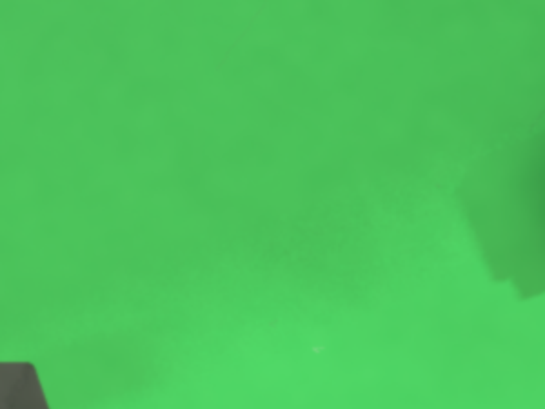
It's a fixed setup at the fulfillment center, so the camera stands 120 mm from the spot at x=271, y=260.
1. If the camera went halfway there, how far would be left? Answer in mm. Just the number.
60
